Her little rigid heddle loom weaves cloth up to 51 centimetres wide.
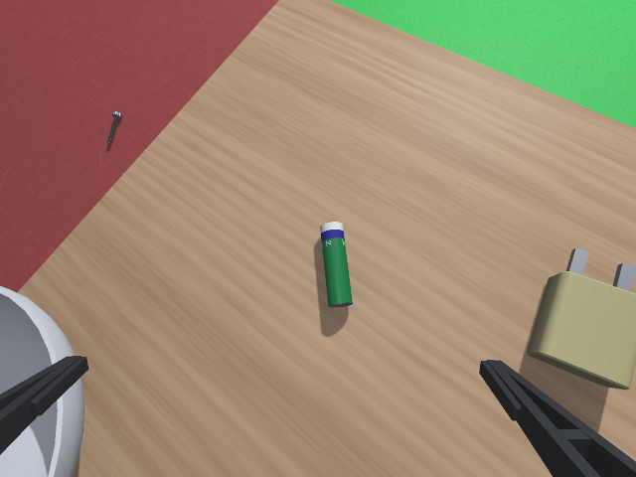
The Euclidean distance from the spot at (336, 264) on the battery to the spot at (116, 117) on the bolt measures 21.8 centimetres.
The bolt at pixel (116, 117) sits 28.6 centimetres from the camera.
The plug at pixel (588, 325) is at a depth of 17 centimetres.
